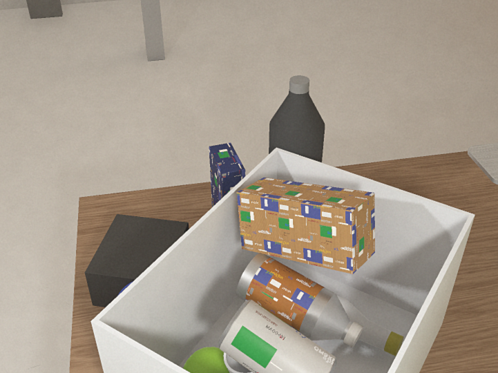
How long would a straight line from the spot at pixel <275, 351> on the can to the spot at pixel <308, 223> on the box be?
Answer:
~175 mm
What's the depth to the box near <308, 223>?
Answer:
~736 mm
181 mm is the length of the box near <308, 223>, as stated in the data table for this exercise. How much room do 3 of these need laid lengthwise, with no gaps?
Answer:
543 mm
